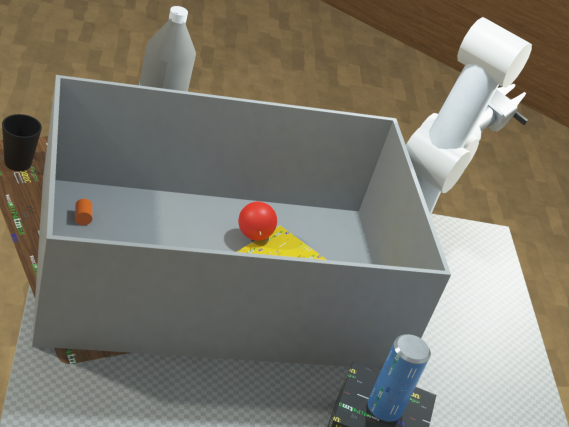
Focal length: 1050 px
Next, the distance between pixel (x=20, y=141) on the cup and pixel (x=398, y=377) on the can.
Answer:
0.8 m
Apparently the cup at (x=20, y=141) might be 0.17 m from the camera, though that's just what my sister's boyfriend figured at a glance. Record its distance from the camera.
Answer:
1.81 m
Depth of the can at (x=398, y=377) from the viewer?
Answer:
1.44 m
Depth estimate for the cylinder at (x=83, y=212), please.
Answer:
1.78 m
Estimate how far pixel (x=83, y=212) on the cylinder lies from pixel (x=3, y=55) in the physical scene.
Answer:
2.17 m
